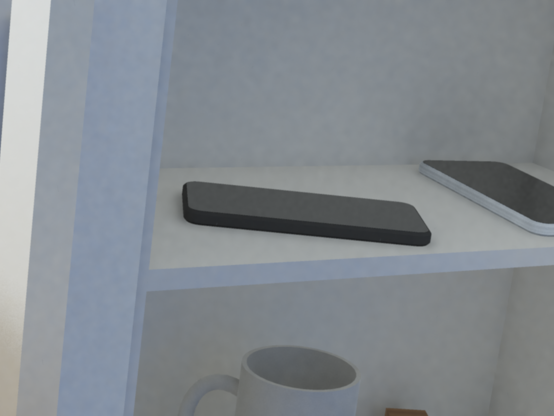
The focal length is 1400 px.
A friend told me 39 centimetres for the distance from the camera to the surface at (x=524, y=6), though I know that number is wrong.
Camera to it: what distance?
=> Approximately 100.7 centimetres.
